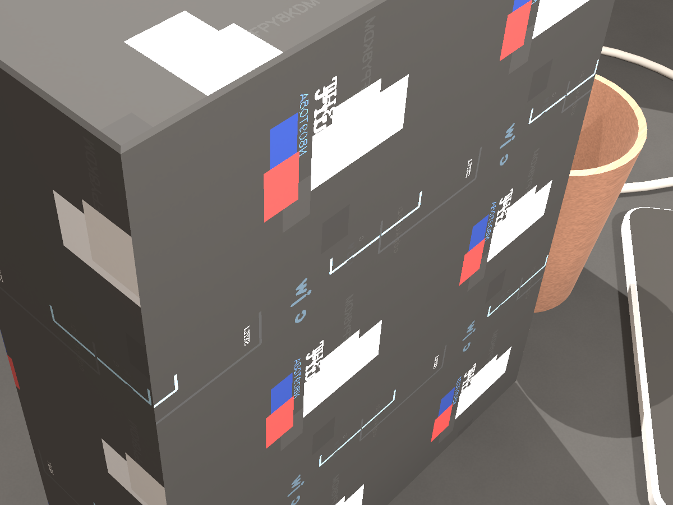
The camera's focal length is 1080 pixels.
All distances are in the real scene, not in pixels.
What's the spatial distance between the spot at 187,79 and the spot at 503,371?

The vector from the spot at 187,79 to the spot at 503,371 has a length of 9.1 inches.

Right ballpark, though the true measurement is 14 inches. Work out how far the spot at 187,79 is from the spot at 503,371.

Straight-line distance, the spot at 187,79 to the spot at 503,371: 14 inches.

